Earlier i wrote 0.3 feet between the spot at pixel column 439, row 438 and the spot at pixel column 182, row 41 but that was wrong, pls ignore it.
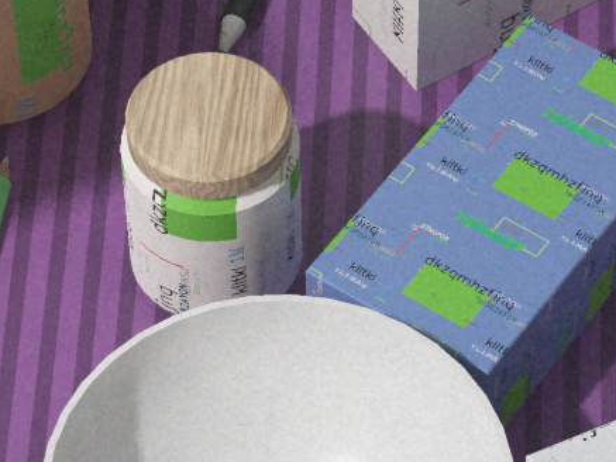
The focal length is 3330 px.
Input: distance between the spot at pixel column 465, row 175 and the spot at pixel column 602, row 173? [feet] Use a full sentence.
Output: Between the spot at pixel column 465, row 175 and the spot at pixel column 602, row 173, the distance is 0.2 feet.
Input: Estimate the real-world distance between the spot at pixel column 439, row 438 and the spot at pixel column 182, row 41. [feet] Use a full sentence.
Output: Between the spot at pixel column 439, row 438 and the spot at pixel column 182, row 41, the distance is 0.9 feet.
